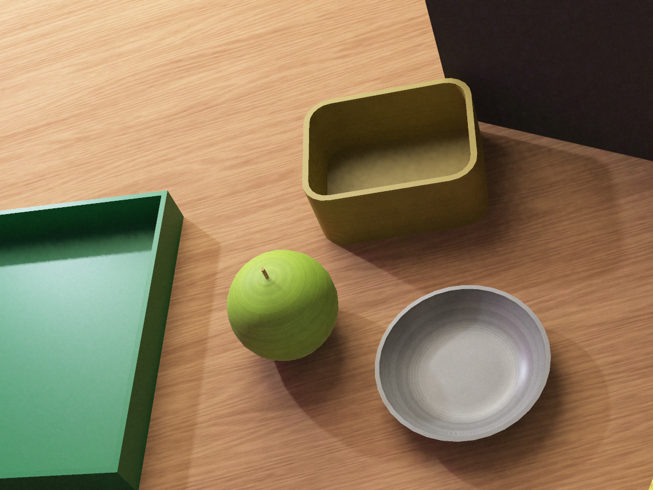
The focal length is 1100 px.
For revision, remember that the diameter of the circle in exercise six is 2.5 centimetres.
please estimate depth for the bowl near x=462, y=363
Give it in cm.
73 centimetres

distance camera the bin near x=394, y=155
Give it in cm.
85 centimetres

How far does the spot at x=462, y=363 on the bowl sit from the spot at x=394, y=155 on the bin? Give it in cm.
19.4 centimetres

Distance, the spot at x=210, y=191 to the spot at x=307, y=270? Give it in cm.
17.9 centimetres

